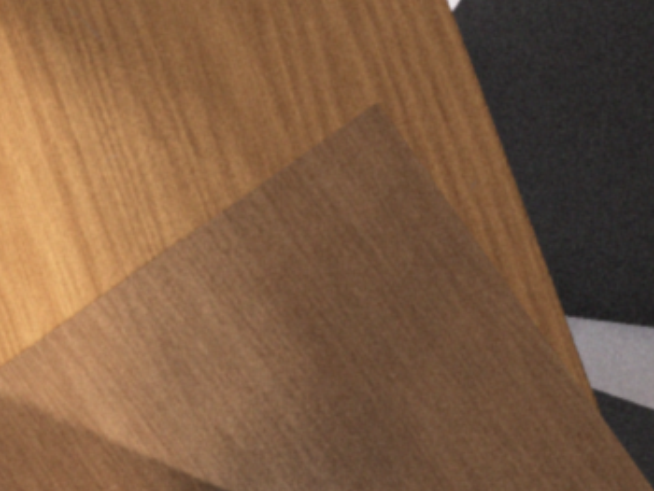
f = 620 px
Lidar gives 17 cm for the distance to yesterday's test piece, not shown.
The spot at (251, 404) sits 27.1 cm from the camera.
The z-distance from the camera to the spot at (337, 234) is 27.8 cm.
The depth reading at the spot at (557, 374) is 28.2 cm.
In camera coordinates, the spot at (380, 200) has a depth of 28 cm.
